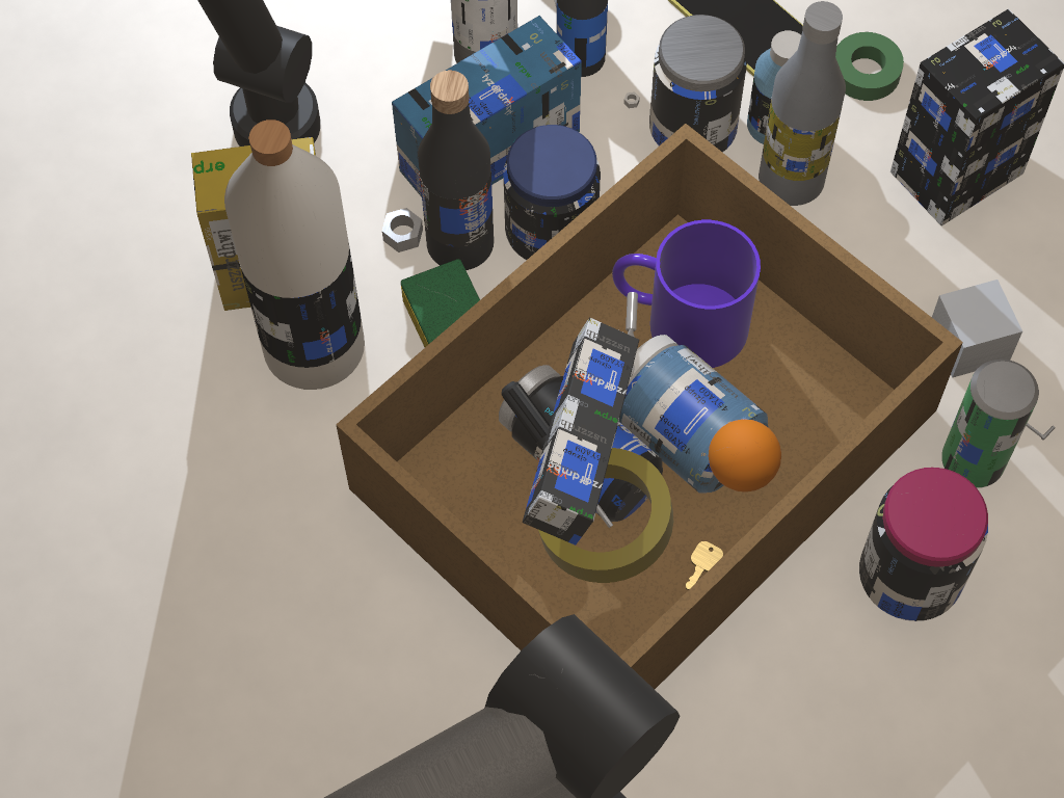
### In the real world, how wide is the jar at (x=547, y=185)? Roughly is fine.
9 centimetres

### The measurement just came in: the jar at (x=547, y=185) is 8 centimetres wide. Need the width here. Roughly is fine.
8 centimetres wide.

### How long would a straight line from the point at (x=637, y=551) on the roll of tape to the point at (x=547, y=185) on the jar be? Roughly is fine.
28 centimetres

